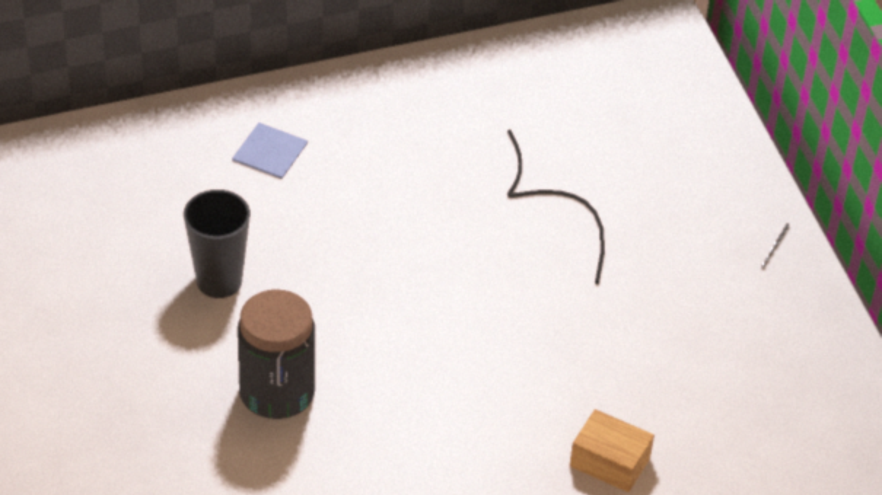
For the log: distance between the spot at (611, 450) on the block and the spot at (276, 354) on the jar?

From the spot at (611, 450) on the block to the spot at (276, 354) on the jar it is 0.33m.

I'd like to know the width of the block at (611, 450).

The width across the block at (611, 450) works out to 0.07m.

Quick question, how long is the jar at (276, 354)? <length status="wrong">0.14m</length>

The overall length of the jar at (276, 354) works out to 0.13m.

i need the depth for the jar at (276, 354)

Along the camera's viewing axis, the jar at (276, 354) is 2.44m out.

